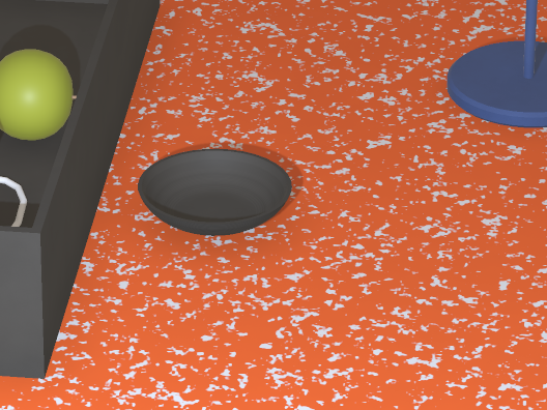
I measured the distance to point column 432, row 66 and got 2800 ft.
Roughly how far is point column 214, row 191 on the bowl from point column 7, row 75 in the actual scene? 0.6 ft.
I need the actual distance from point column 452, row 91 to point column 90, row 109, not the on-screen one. 1.2 ft.
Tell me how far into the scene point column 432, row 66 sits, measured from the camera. 2800 ft can't be right. It looks like about 9.9 ft.
